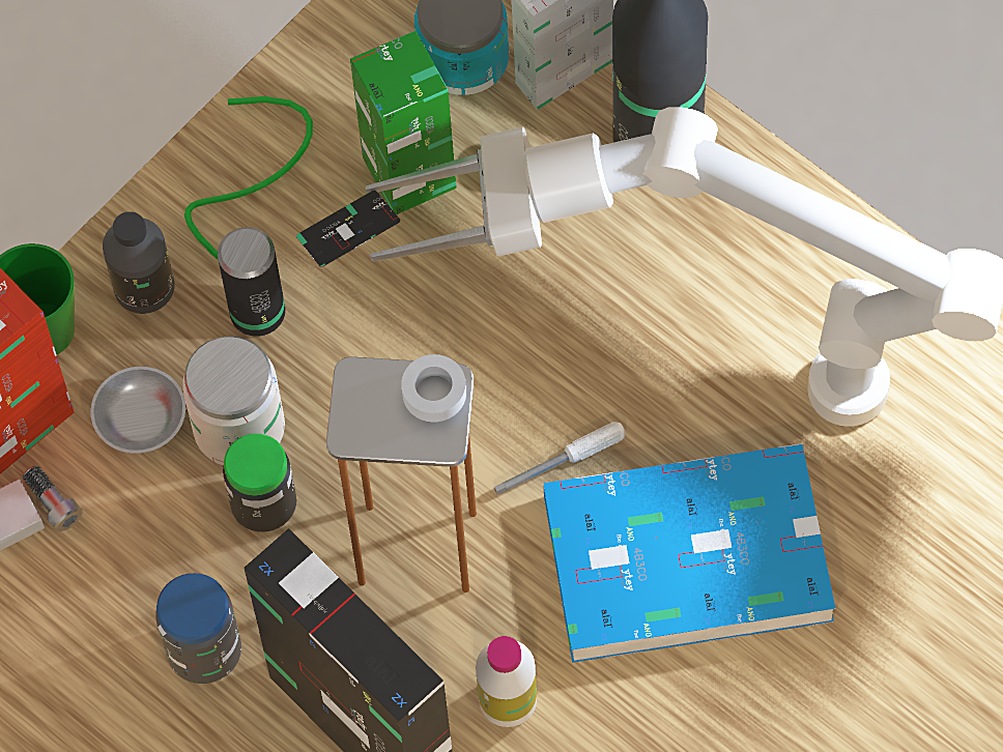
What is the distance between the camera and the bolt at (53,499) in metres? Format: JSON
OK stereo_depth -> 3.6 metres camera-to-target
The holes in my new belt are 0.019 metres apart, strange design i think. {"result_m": 3.6}
